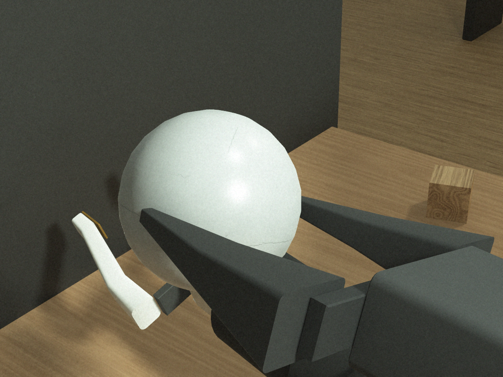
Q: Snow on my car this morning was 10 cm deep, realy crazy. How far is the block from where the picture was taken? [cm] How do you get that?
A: Actual size ≈ 3.9 cm
Edges: (428, 191), (471, 196)
Apparent size = √((471 − 428)² + (196 − 191)²) = 43 px
Focal length ≈ 840 px
Depth = focal length × actual size / apparent size = 840 × 3.9 / 43 = 76.2 cm
